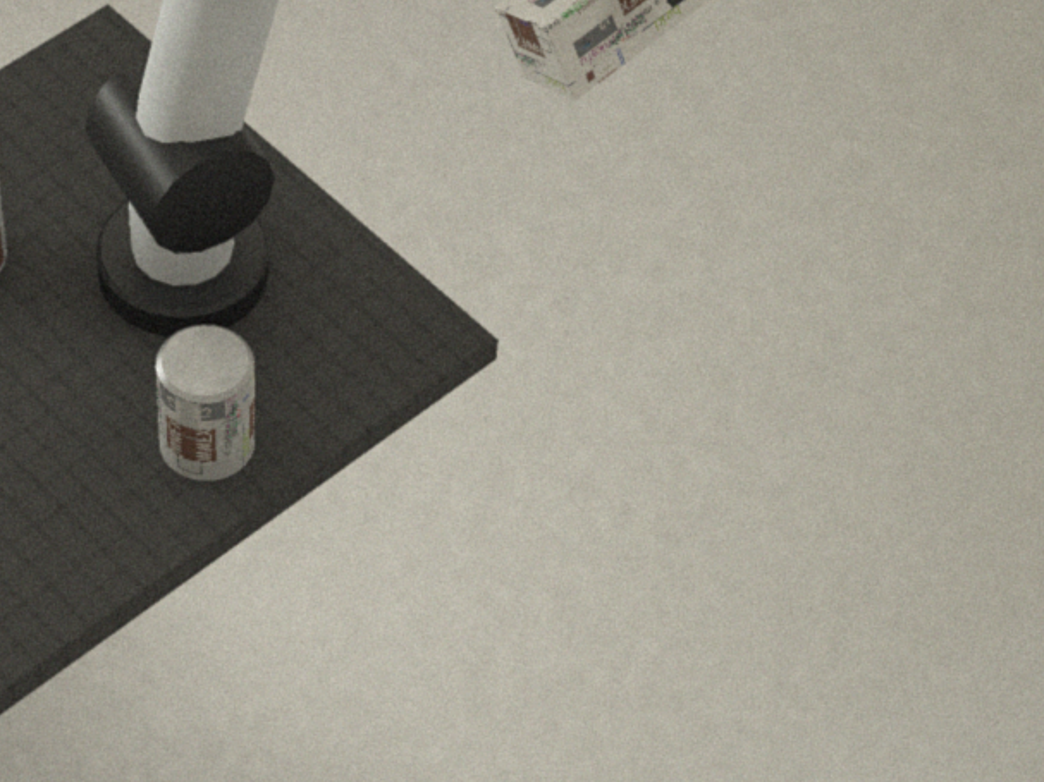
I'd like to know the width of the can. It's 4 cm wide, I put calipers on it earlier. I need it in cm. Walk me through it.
Physical size ≈ 4.0 cm (as stated)
No estimate is needed, so the answer is 4.0 cm.
